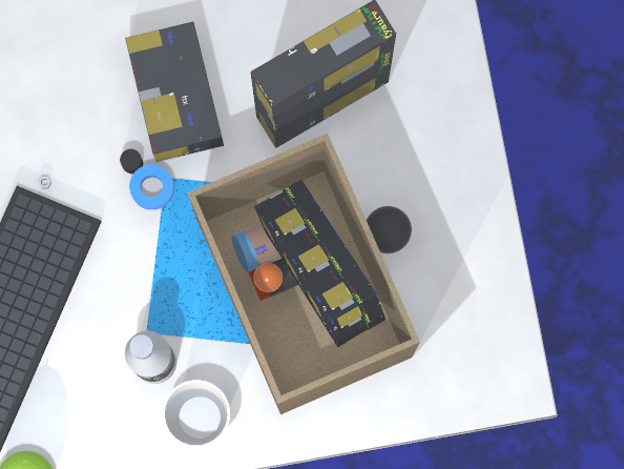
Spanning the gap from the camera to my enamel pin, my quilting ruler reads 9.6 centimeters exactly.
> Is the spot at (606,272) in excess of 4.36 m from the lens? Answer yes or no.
no
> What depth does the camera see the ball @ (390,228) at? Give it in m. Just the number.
2.75
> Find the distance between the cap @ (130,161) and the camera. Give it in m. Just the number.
2.8
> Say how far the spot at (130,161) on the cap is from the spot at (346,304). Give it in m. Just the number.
0.44
